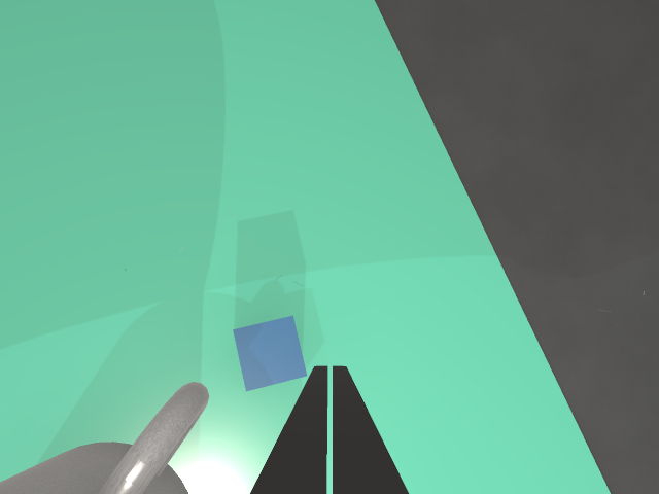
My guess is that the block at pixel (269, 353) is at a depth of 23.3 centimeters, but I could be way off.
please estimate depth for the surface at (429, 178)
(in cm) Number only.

27.9

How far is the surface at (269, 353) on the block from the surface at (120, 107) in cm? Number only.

13.3

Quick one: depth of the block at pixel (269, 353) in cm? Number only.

22.8

